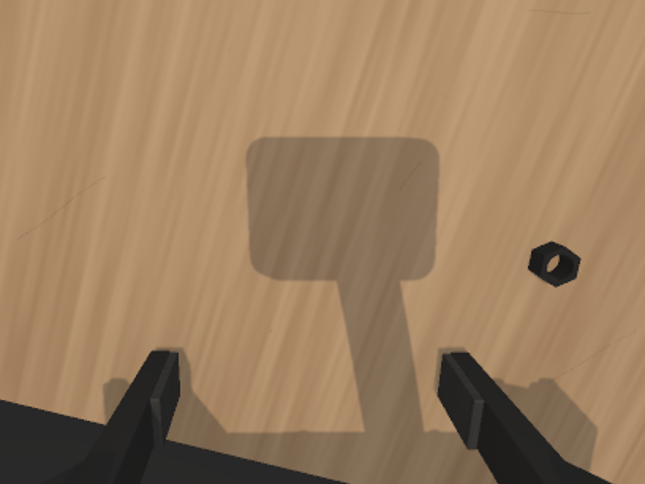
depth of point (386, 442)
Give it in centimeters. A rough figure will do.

Point (386, 442) sits about 12 cm away.

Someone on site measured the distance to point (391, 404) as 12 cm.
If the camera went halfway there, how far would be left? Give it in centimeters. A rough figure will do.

Going by the figure you gave, it's 6 cm.

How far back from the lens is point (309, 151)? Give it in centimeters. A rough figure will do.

That's 9 cm.

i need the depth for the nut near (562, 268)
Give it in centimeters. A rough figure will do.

That's 11 cm.

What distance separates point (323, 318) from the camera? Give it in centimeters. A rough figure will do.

The camera is 11 cm from point (323, 318).

